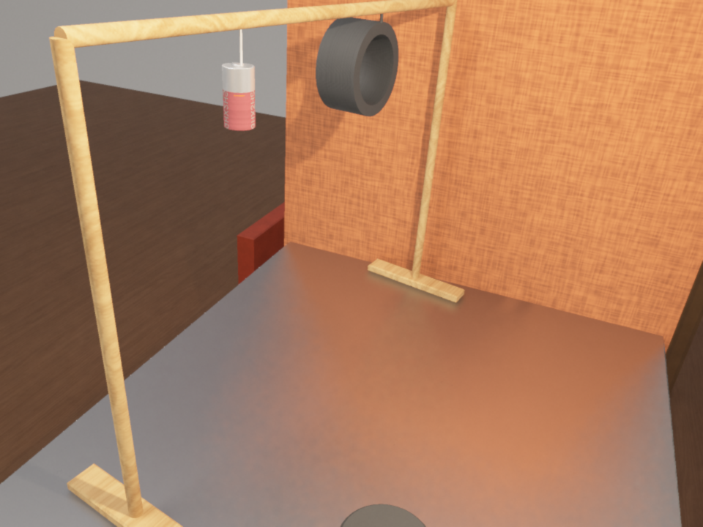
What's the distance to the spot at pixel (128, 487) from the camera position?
around 519 mm
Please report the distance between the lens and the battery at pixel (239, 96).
around 481 mm
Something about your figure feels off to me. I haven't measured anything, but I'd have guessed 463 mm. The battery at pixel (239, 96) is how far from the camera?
around 481 mm
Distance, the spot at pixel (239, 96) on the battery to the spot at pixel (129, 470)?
around 328 mm
